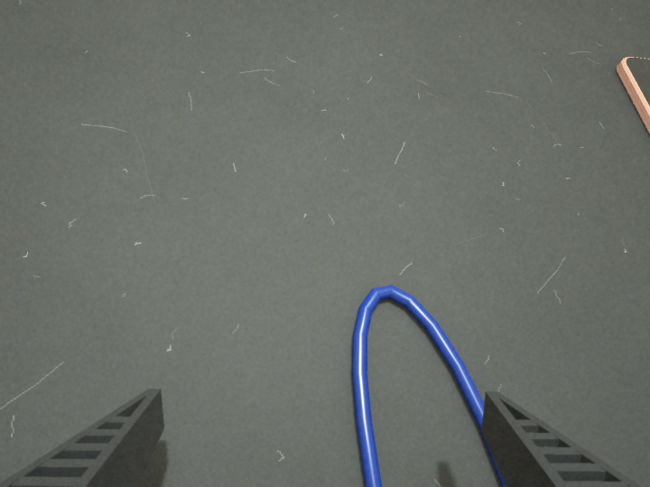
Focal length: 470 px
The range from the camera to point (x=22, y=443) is 15 centimetres.
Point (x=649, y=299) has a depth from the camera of 23 centimetres.
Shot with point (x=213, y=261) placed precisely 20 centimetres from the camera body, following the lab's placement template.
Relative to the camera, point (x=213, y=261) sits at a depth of 20 centimetres.
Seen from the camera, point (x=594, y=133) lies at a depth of 29 centimetres.
